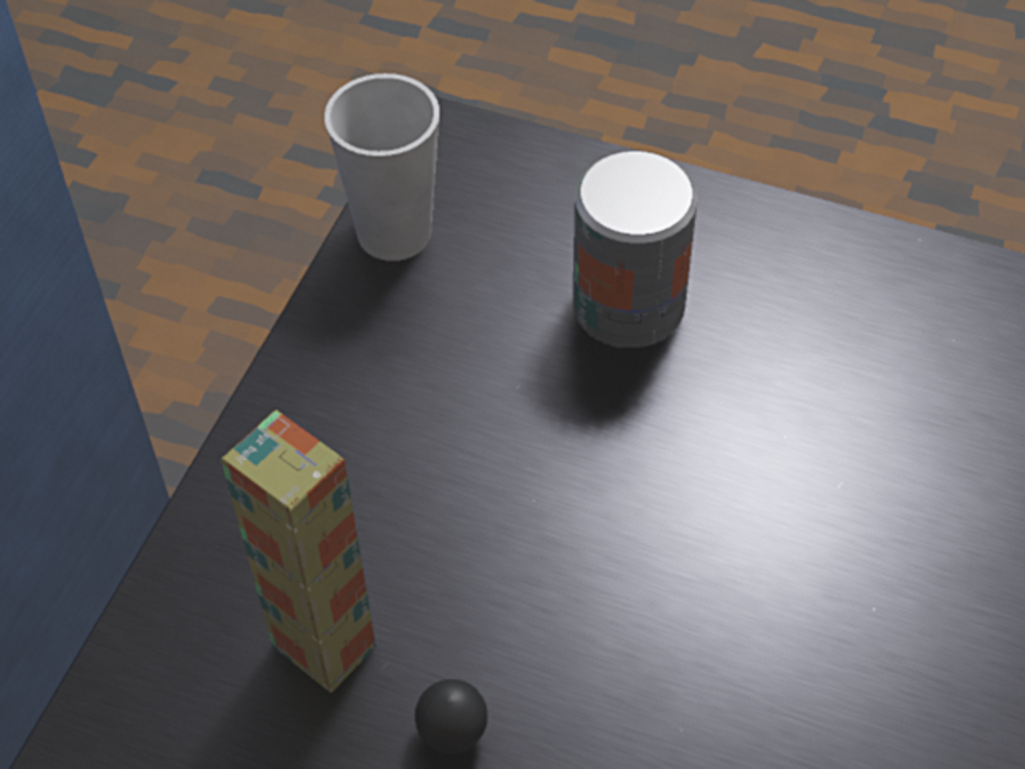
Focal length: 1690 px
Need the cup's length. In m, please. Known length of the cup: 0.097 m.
0.097 m
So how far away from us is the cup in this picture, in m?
about 0.832 m
